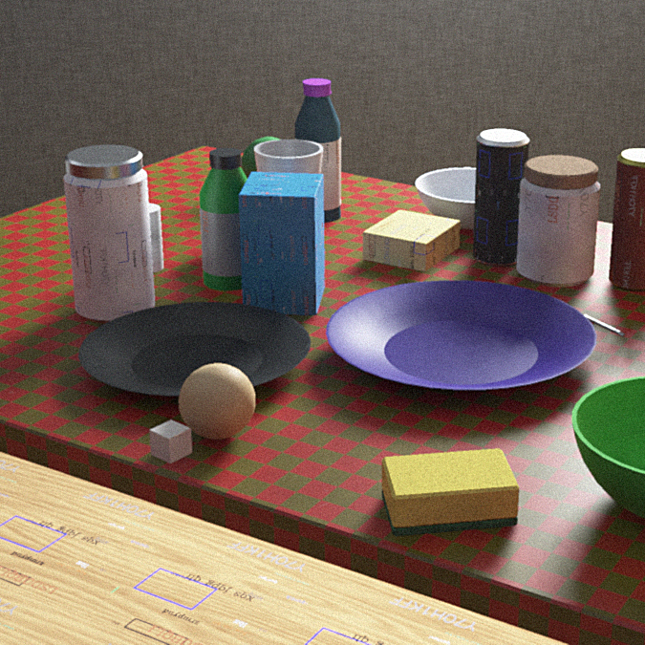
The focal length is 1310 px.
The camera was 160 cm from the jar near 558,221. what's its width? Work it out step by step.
Distance from the camera ≈ 160.0 cm, as given
Edges: (518, 219), (597, 222)
Span in the image = √((597 − 518)² + (222 − 219)²) = 79 px
Physical span = distance from the camera × span in the image ÷ focal length = 160.0 × 79 ÷ 1310 = 9.6 cm
